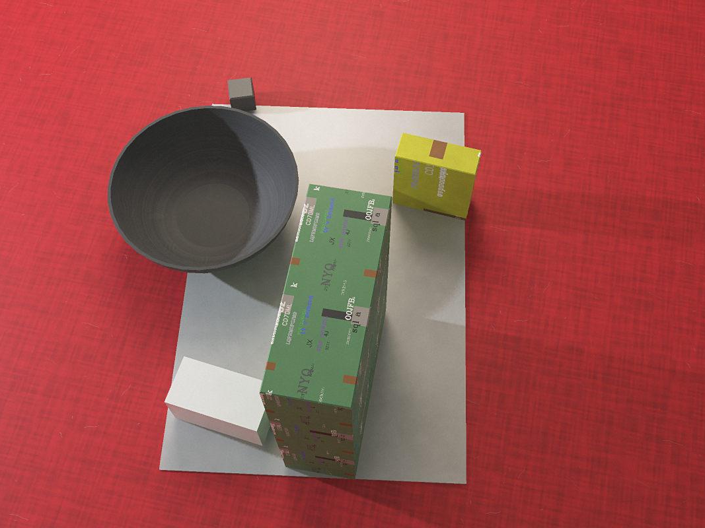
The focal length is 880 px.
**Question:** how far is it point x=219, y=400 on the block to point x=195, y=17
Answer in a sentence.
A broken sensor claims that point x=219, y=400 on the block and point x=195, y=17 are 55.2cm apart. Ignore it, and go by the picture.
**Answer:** The distance from point x=219, y=400 on the block to point x=195, y=17 is 46.6cm.

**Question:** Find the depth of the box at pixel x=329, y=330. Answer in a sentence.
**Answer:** The z-distance from the camera to the box at pixel x=329, y=330 is 59.2cm.

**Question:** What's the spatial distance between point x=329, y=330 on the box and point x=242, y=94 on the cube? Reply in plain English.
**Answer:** Straight-line distance, point x=329, y=330 on the box to point x=242, y=94 on the cube: 39.7cm.

